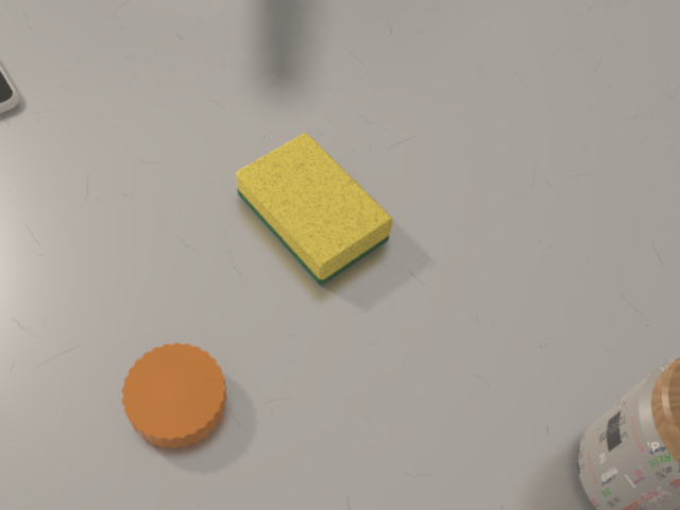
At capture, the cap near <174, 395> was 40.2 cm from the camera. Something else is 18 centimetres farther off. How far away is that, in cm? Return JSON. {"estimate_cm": 58.2}
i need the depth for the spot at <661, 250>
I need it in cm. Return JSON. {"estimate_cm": 49.9}
